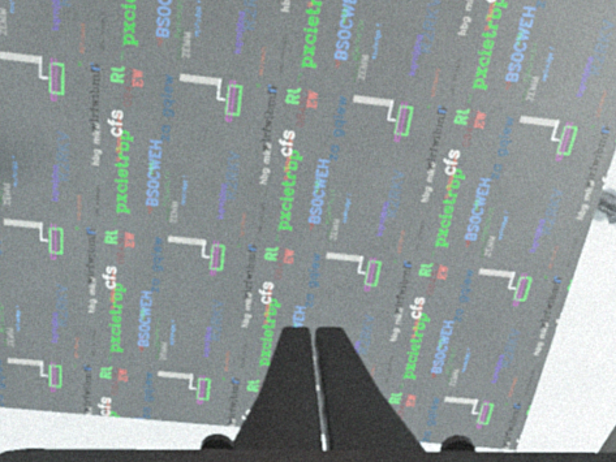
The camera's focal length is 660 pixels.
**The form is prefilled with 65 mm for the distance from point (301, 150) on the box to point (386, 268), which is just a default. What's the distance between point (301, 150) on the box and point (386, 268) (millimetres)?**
About 56 mm, straight-line.

